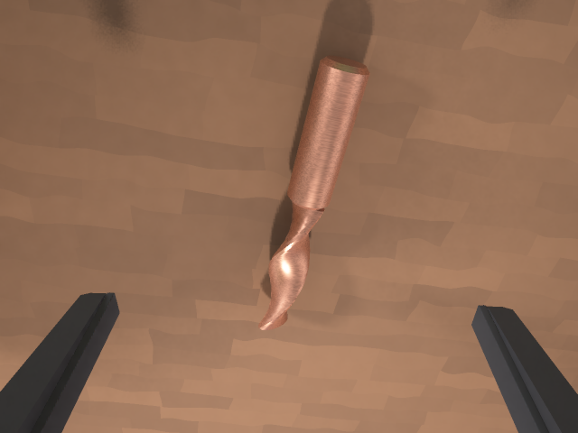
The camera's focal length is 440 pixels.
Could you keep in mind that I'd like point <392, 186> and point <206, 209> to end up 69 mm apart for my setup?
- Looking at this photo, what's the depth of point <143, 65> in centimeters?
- Around 11.2 centimeters
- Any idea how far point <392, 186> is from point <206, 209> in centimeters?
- Around 5.8 centimeters
